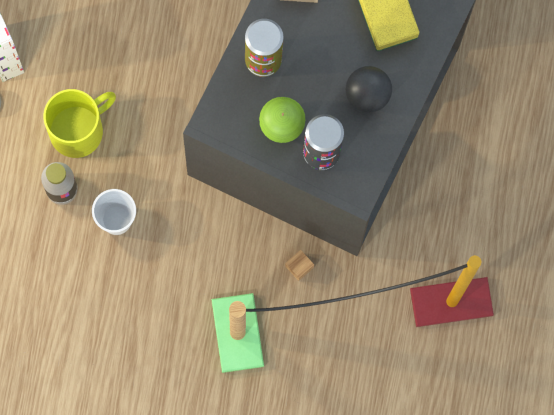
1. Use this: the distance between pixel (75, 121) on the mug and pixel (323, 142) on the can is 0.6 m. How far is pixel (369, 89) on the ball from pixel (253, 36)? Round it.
0.2 m
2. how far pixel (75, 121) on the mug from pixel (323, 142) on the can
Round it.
The stated value is 0.6 m.
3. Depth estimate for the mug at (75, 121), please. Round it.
3.9 m from the camera.
